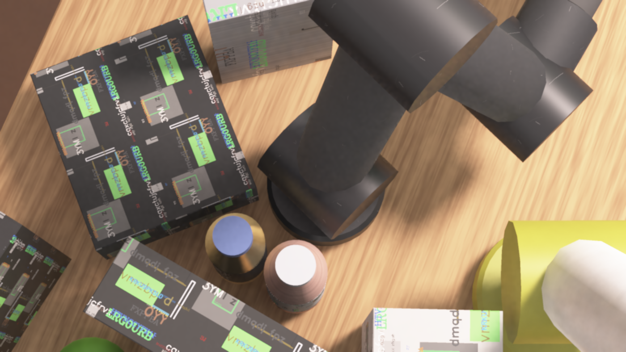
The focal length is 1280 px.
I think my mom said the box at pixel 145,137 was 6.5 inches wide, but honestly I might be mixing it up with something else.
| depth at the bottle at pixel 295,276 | 37.1 inches |
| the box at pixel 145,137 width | 5.5 inches |
